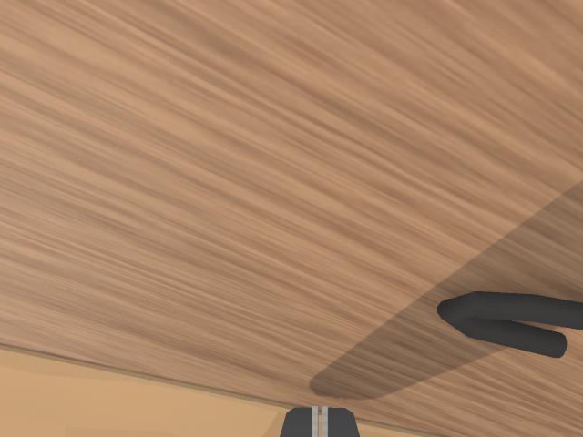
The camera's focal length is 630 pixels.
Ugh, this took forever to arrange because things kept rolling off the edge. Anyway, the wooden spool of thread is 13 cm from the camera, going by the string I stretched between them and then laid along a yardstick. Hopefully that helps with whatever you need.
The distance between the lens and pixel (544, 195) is 7 cm.
